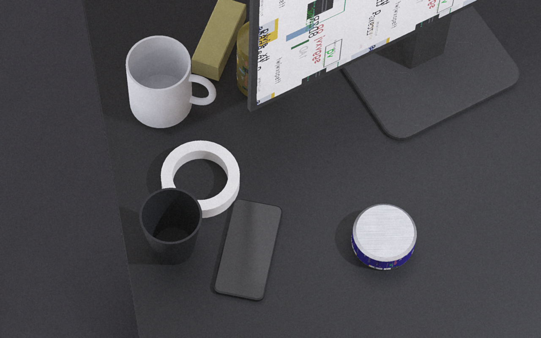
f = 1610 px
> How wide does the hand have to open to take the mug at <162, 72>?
0.1 m or so.
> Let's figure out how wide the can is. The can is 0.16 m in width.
0.16 m wide.
